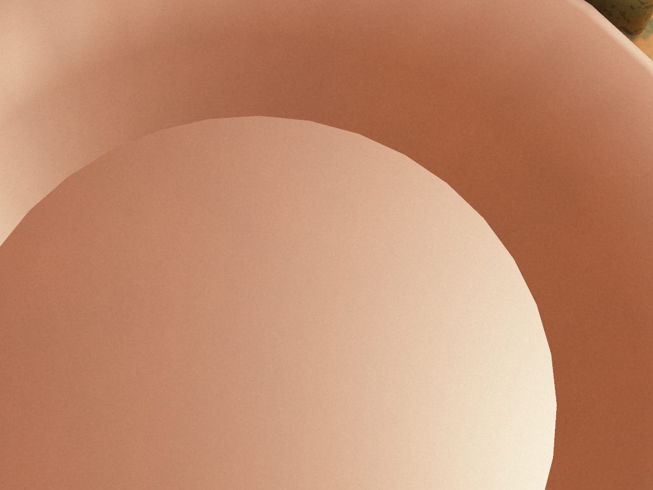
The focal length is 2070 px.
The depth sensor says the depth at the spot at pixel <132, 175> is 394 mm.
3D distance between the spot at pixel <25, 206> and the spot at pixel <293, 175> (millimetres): 51
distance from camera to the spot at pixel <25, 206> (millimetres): 392
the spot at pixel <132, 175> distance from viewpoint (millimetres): 394
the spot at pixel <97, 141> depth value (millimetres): 395
